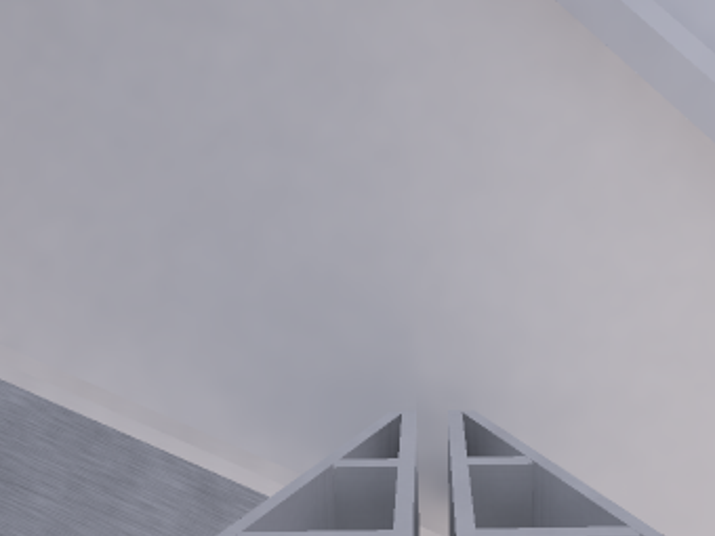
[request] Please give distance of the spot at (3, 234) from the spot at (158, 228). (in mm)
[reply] 22
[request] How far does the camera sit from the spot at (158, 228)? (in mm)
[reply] 140
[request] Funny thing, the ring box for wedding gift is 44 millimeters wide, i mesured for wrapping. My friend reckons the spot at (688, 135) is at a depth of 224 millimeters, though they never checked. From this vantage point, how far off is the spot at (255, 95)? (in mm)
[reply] 147
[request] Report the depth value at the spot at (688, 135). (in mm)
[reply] 143
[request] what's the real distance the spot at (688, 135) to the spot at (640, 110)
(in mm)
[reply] 8
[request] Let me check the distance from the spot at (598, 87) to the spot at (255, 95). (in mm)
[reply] 51
